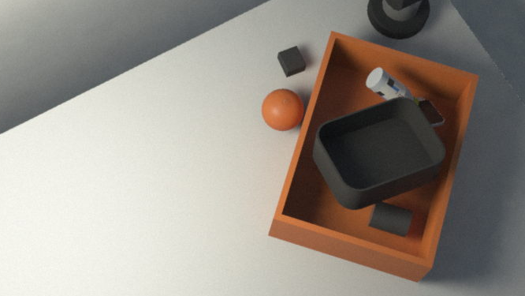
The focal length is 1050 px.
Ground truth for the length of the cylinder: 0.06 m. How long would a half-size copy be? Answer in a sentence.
Going by the figure you gave, it's 0.03 m.
